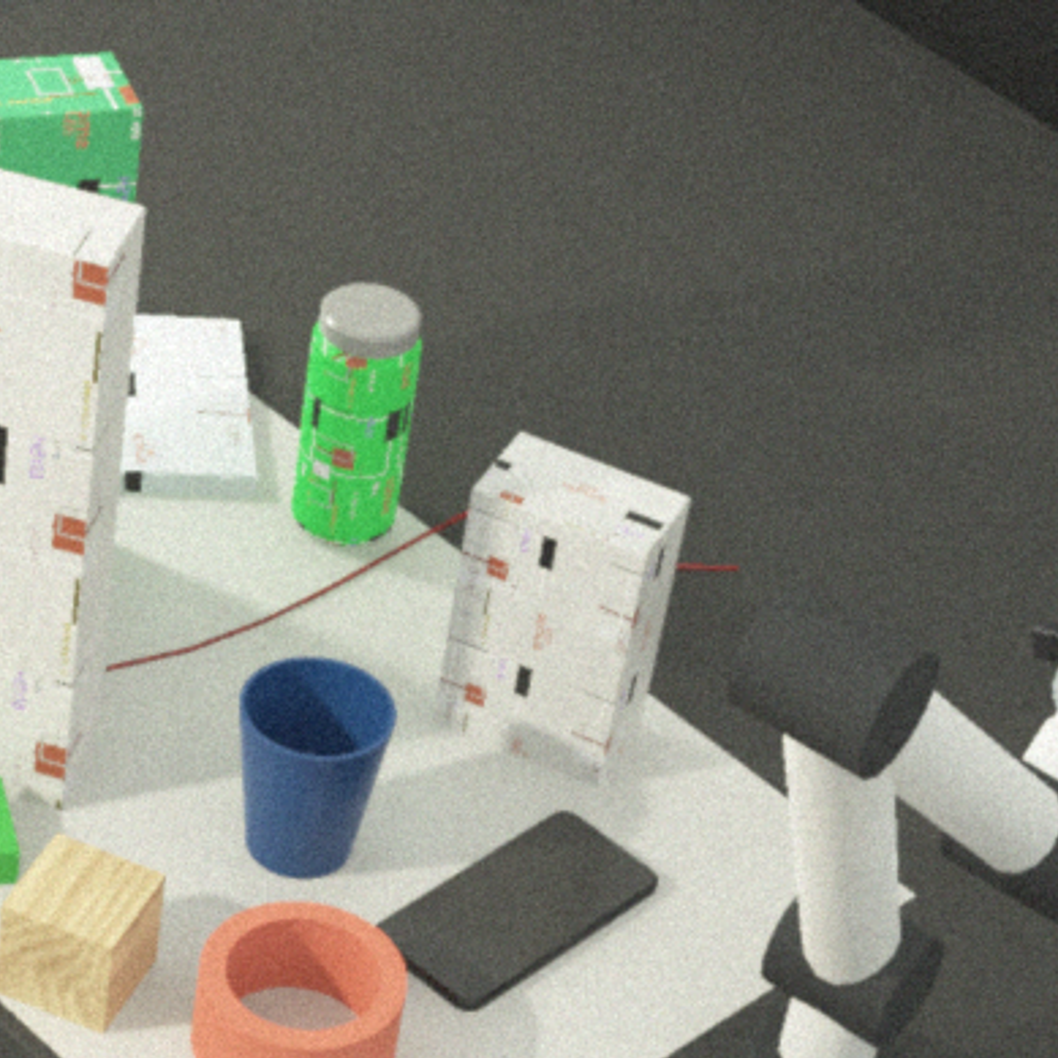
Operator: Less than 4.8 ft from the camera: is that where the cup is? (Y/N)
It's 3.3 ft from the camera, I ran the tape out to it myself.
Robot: Y
